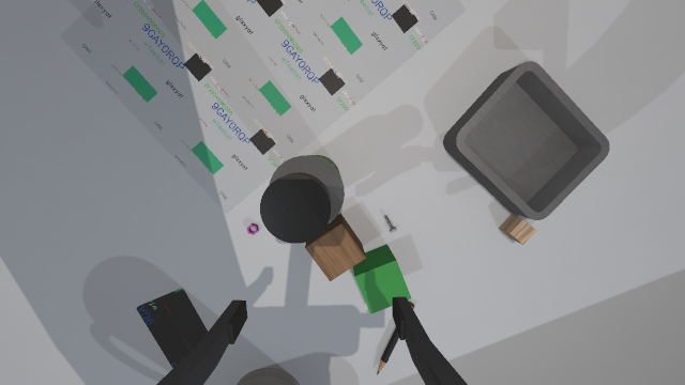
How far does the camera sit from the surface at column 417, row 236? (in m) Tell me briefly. That's 0.261 m.
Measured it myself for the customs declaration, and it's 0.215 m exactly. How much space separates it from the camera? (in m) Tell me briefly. The depth is 0.215 m.
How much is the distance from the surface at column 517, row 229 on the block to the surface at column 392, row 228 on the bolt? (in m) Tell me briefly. 0.099 m
